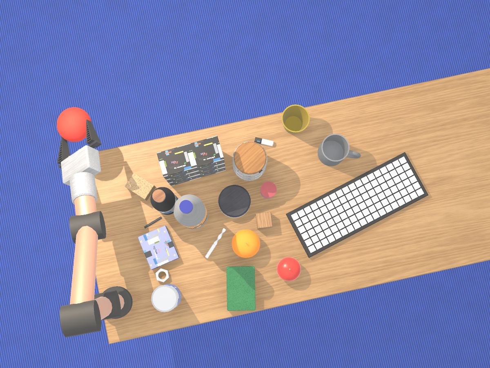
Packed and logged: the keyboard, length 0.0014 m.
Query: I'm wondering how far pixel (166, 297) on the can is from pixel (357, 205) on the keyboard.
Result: The distance is about 0.55 m.
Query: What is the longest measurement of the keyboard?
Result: 0.0014 m can't be right. It looks like about 0.36 m.
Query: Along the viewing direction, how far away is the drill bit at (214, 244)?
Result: Depth: 1.99 m.
